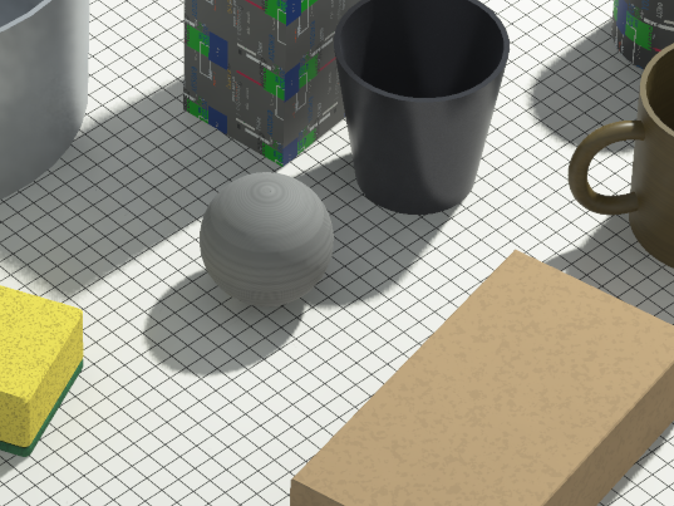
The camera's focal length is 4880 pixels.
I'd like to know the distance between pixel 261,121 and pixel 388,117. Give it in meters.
~0.09 meters
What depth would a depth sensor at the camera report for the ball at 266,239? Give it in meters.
~2.39 meters
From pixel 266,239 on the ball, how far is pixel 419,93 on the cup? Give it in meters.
~0.16 meters
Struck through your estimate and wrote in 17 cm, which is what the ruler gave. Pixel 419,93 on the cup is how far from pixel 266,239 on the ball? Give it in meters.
0.17 meters
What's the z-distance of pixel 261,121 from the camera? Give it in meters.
~2.59 meters
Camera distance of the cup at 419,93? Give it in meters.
~2.6 meters
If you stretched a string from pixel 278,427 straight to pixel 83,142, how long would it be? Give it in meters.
~0.24 meters
